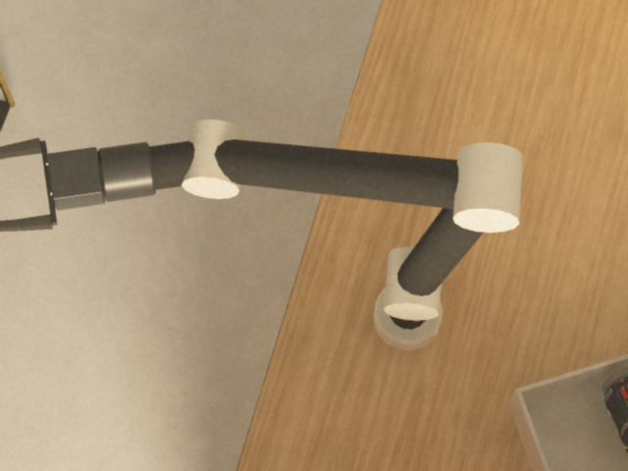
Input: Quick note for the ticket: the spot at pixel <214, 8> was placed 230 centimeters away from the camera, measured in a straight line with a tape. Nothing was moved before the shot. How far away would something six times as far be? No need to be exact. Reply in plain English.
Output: That comes to 1380 centimeters.
